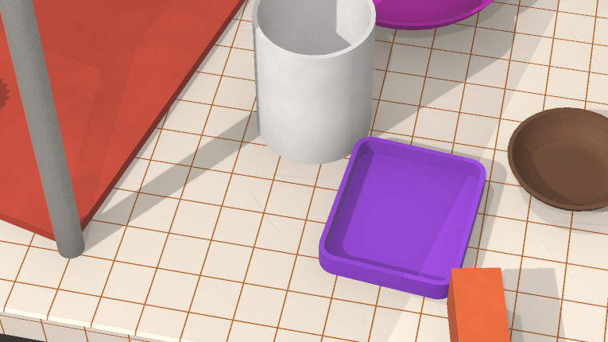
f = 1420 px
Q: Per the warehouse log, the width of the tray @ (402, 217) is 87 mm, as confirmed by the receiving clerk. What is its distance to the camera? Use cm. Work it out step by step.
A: Real size = 8.7 cm (given)
Opposite edges: (335, 200), (471, 233)
Size in the image = sqrt((471 - 335)^2 + (233 - 200)^2) = 140 px
Depth = focal length * real size / size in the image = 1420 * 8.7 / 140 = 88.2 cm
